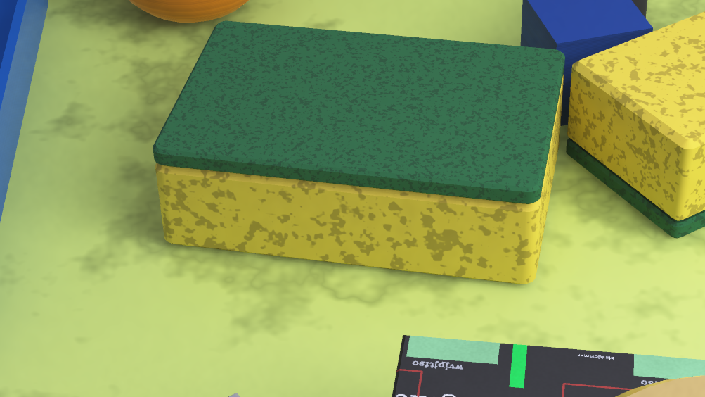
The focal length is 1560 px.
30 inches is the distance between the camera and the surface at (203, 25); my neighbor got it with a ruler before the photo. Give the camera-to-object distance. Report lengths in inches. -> 30 inches.
